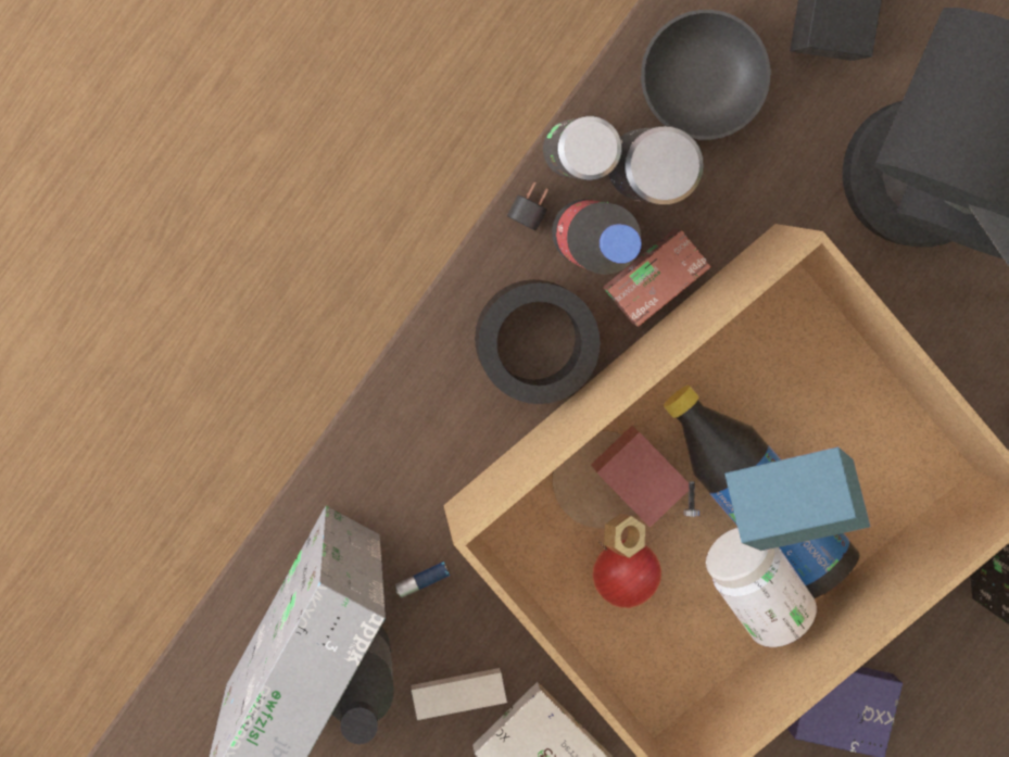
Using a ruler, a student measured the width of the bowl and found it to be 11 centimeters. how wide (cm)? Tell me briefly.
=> 11 centimeters wide.
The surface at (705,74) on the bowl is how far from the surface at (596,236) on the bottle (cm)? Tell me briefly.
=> It comes to 25 centimeters.
